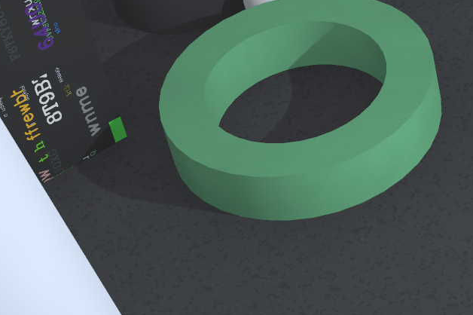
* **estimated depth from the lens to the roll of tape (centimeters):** 66.8
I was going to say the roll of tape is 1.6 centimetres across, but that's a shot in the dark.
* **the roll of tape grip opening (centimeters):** 11
